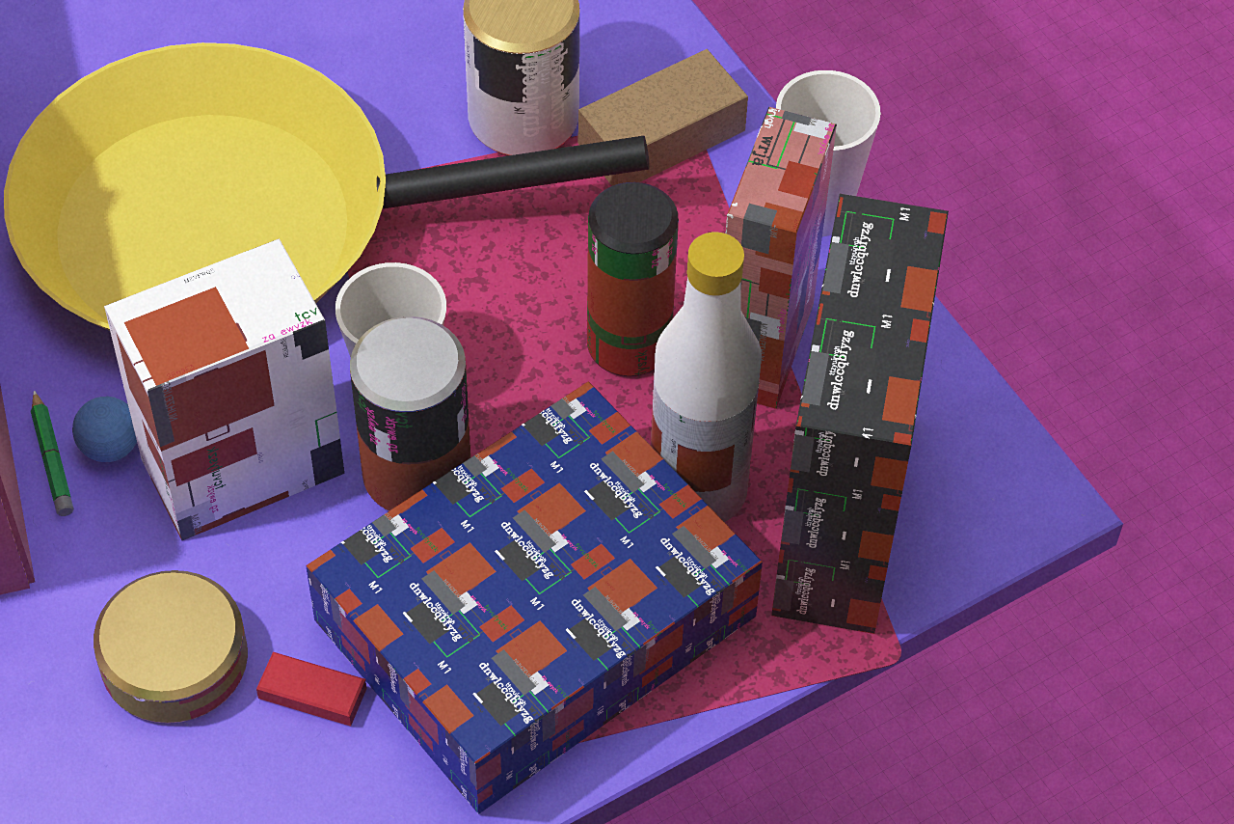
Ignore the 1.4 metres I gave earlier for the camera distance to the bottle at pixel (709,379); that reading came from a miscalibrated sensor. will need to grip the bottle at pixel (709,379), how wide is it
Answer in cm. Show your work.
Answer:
Depth ≈ 149.4 cm
Edges: (654, 370), (759, 380)
Size in pixels = √((759 - 654)² + (380 - 370)²) = 105 px
Focal length ≈ 2670 px
True size = depth × size in pixels / focal length = 149.4 × 105 / 2670 = 5.9 cm
